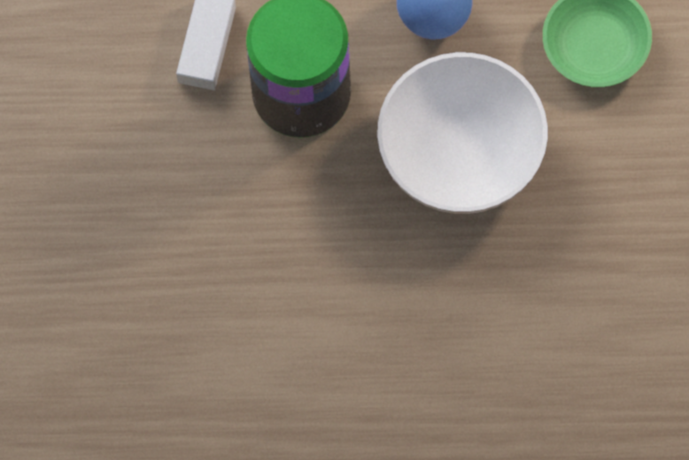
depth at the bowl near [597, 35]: 9.3 ft.
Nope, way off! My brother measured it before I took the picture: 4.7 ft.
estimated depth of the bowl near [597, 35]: 4.7 ft.
